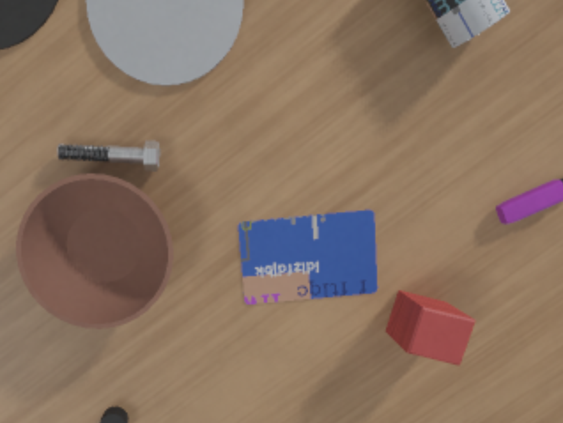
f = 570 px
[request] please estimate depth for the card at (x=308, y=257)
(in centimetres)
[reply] Approximately 36.5 centimetres
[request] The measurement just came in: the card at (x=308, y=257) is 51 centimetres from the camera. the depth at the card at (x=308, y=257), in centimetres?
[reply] 51 centimetres
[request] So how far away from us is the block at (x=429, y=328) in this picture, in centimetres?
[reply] Approximately 46.5 centimetres
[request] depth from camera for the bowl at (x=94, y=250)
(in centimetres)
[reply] Approximately 48.1 centimetres
